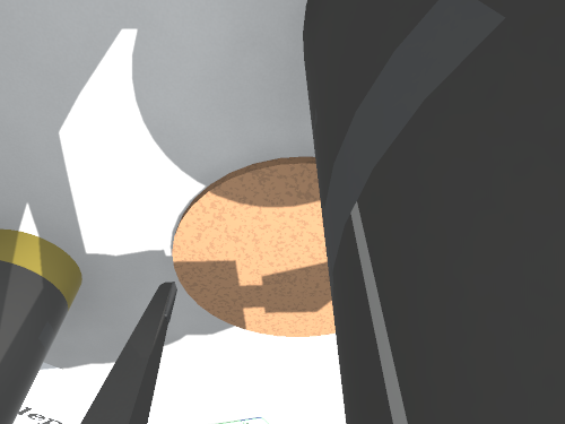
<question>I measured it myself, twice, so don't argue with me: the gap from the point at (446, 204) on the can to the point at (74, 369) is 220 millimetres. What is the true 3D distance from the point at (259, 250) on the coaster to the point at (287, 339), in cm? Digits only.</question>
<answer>6.3</answer>
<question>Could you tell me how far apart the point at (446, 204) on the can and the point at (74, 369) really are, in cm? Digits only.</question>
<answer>22</answer>
